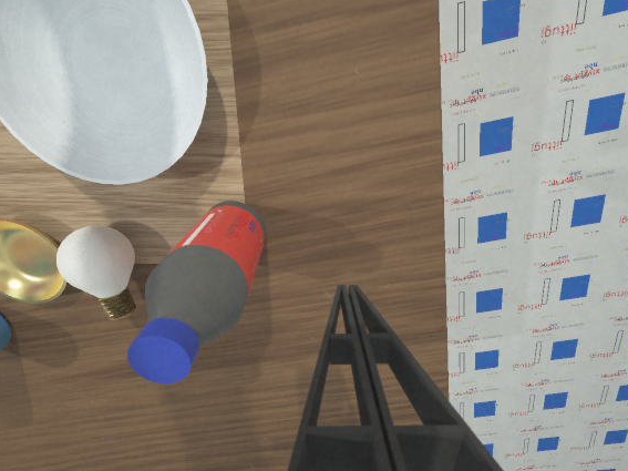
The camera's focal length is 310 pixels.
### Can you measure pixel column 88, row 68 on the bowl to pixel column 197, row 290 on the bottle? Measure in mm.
approx 206 mm

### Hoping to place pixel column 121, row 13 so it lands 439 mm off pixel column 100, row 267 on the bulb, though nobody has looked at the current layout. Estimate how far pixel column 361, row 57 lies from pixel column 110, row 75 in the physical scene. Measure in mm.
Roughly 195 mm in a straight line.

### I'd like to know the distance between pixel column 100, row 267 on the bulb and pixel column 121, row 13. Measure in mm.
Just about 193 mm.

